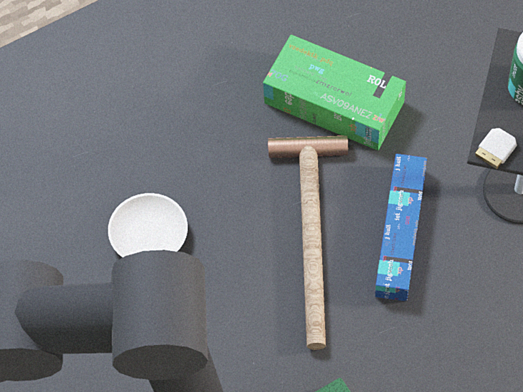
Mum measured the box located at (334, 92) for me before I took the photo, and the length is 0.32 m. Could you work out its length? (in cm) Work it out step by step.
Real span ≈ 32.0 cm (your figure)
So the length is 32.0 cm.
